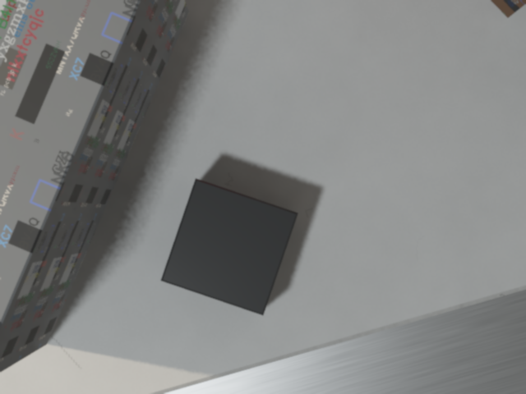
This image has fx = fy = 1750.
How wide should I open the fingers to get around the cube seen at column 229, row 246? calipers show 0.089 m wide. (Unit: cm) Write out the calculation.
True size = 8.9 cm (from the question)
So the width is 8.9 cm.
